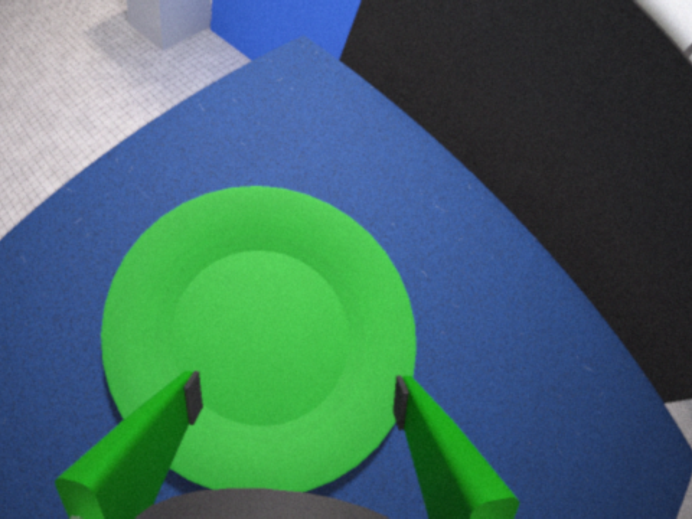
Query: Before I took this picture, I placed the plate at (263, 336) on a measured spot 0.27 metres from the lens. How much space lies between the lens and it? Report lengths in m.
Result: 0.27 metres
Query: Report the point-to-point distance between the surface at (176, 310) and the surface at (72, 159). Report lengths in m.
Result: 1.04 metres
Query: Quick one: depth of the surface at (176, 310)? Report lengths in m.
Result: 0.26 metres
